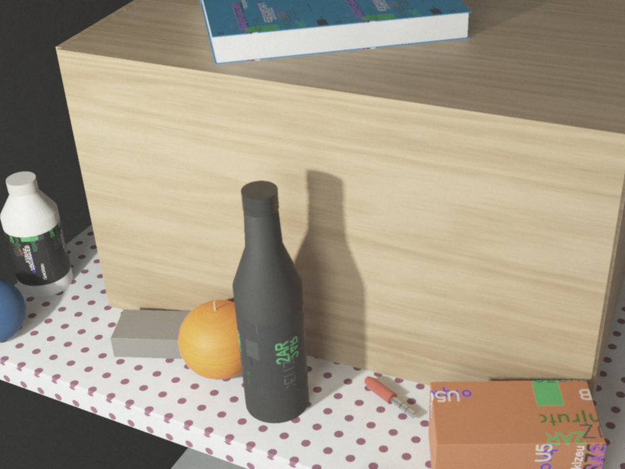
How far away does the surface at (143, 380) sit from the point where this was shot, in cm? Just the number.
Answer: 91.4
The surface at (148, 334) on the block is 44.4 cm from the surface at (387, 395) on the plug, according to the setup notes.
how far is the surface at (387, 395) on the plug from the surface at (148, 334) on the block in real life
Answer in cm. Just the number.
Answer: 44.4
